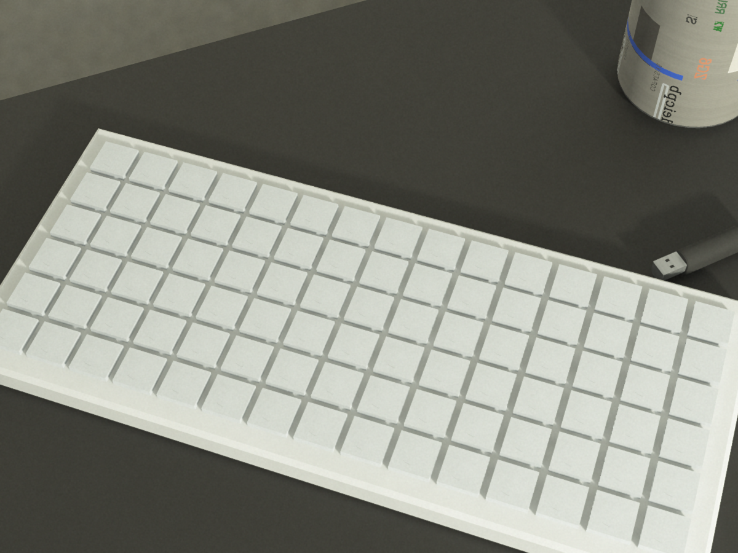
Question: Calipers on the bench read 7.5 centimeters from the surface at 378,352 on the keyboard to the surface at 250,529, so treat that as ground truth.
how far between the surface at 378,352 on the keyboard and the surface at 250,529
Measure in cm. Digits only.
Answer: 7.5

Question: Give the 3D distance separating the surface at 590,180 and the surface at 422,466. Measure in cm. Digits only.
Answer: 15.1

